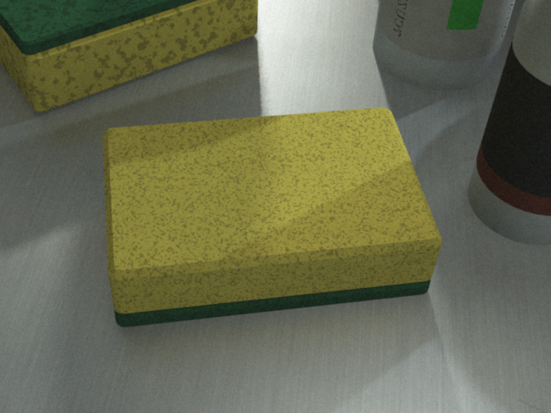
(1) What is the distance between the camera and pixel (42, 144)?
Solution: ~310 mm
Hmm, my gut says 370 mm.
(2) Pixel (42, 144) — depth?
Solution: ~310 mm
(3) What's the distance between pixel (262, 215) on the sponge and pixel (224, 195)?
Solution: ~14 mm
